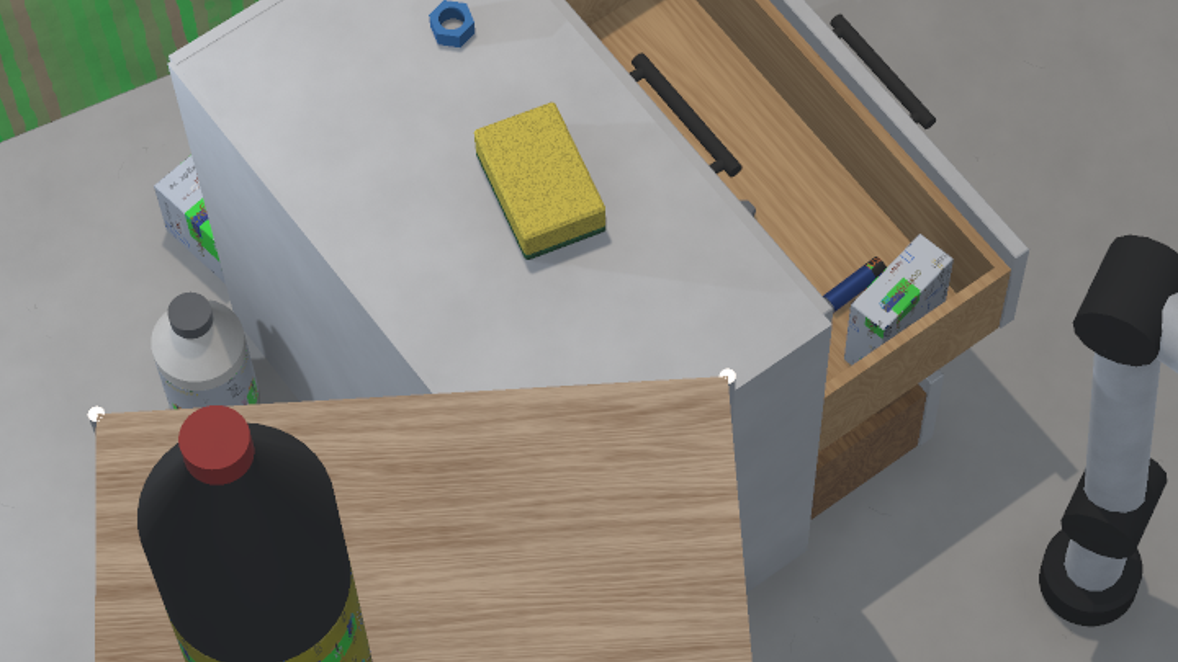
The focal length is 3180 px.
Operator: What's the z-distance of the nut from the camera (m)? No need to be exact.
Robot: 2.1 m
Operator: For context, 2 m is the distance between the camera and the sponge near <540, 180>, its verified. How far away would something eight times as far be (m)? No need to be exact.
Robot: 16 m
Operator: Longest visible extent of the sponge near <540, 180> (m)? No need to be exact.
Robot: 0.1 m
